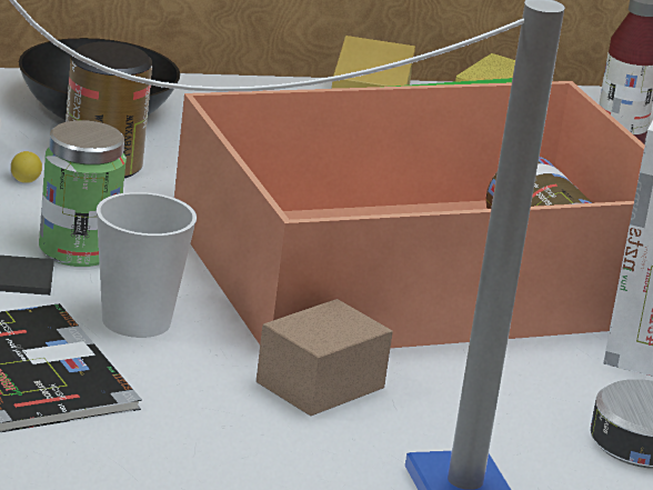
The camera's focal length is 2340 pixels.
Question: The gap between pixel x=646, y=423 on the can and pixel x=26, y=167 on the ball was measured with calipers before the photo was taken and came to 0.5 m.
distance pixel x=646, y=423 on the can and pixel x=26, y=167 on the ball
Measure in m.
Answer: 0.5

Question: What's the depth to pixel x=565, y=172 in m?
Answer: 1.71

